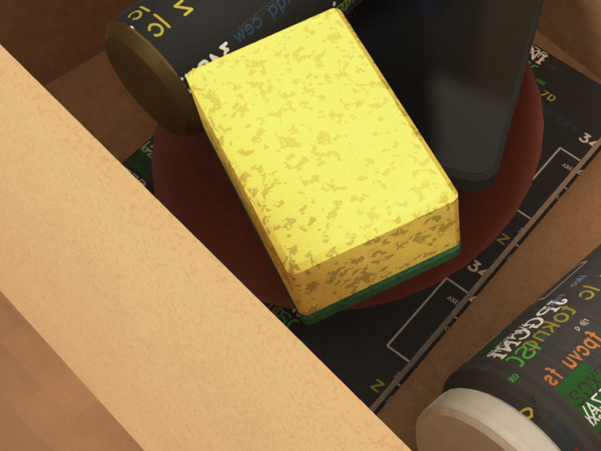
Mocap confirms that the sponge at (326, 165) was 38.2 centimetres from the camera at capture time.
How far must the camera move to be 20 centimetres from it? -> It works out to 18.2 centimetres.
